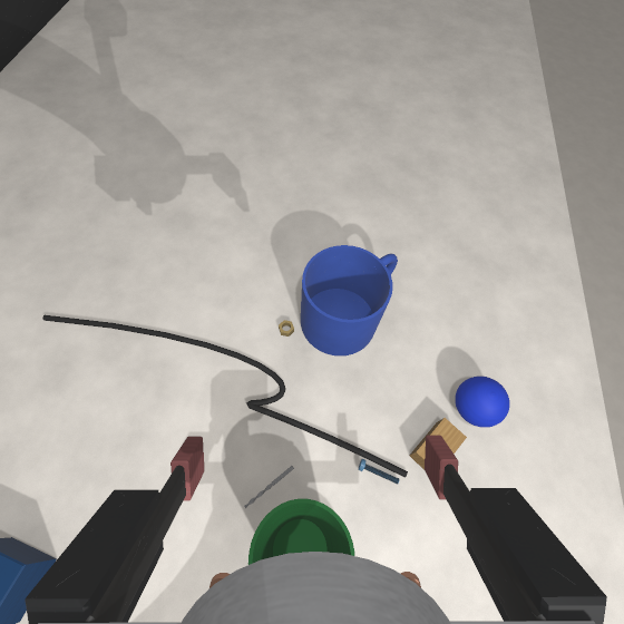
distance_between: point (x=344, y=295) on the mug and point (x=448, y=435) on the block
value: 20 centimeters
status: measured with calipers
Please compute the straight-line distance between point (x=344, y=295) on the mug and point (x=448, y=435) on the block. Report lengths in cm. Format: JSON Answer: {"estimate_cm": 20}
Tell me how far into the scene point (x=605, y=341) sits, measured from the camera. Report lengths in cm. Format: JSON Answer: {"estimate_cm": 157}
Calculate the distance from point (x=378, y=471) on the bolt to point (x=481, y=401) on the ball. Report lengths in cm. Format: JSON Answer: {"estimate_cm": 13}
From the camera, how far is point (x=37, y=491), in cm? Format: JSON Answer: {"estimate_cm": 37}
